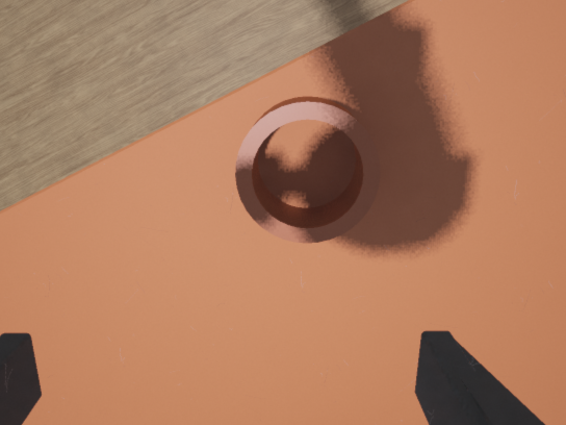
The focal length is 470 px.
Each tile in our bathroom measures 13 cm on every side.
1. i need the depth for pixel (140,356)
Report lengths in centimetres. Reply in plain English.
Somewhere near 42.6 cm.
